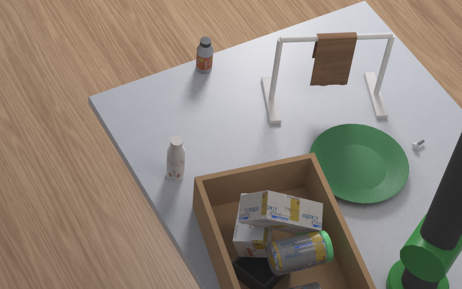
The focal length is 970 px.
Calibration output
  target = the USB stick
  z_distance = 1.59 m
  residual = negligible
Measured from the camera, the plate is 2.48 m away.
